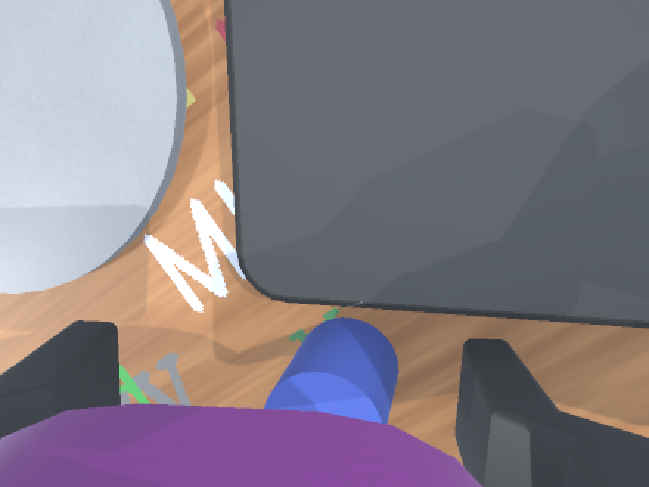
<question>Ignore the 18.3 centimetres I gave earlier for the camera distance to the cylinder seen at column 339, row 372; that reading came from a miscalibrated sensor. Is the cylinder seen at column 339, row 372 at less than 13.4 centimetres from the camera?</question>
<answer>Yes</answer>
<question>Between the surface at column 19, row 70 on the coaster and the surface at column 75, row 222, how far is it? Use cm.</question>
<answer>Roughly 3.1 centimetres</answer>
